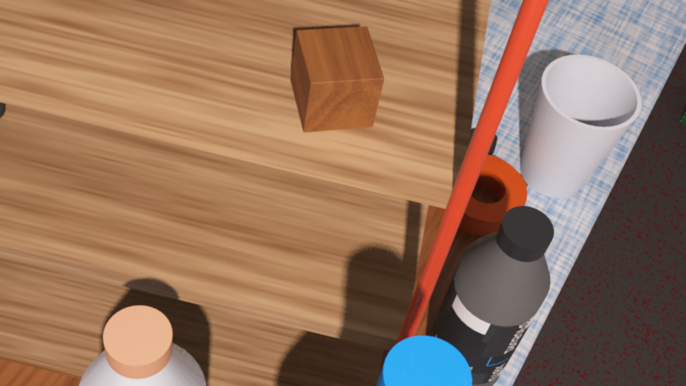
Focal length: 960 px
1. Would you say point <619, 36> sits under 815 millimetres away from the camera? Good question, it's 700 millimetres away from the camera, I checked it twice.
yep
